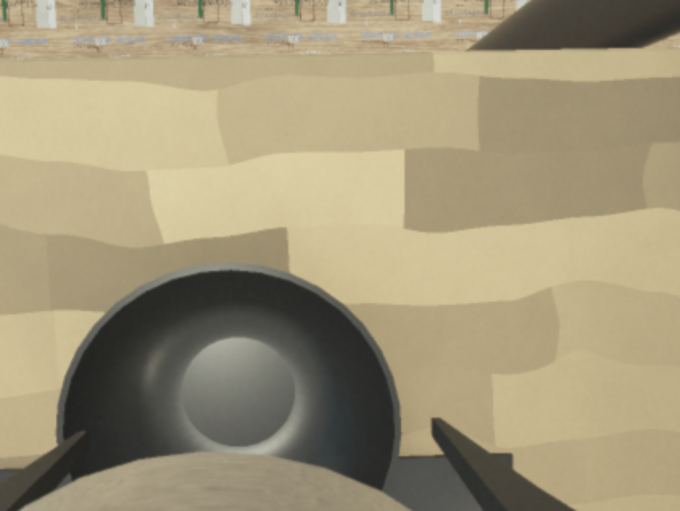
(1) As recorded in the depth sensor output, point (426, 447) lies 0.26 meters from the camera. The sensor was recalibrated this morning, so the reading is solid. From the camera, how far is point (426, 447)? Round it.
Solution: The distance between the lens and point (426, 447) is 0.26 meters.
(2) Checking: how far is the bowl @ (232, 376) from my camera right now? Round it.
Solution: The range from the camera to the bowl @ (232, 376) is 0.23 meters.
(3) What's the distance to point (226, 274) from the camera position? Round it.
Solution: In camera coordinates, point (226, 274) has a depth of 0.2 meters.
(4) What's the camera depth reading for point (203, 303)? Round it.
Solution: Measured from the camera, point (203, 303) is 0.22 meters away.
